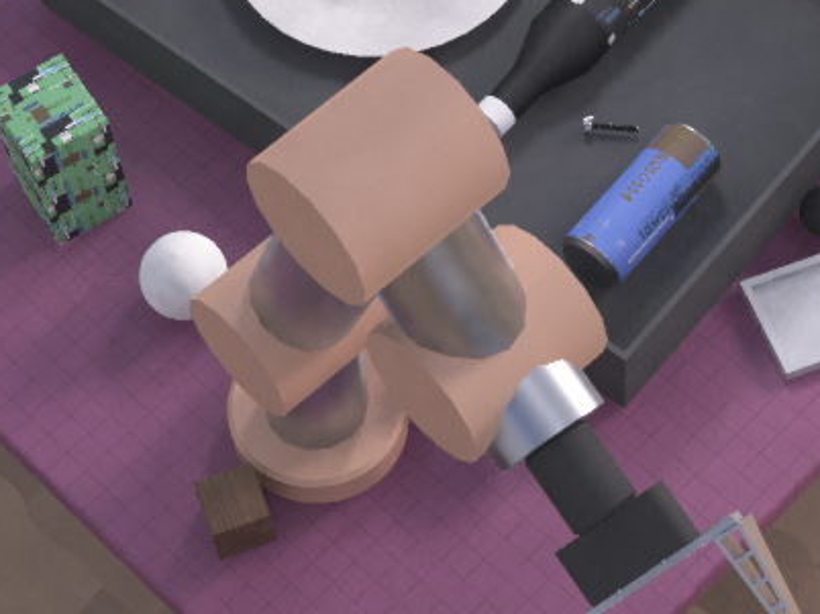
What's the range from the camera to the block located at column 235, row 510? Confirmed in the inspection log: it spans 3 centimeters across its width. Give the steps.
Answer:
Actual size = 3.0 cm (from the question)
Opposite edges: (207, 521), (263, 501)
Size in pixels = √((263 − 207)² + (521 − 501)²) = 59 px
Focal length ≈ 2520 px
Distance = focal length × actual size ÷ size in pixels = 2520 × 3.0 ÷ 59 = 128.1 cm
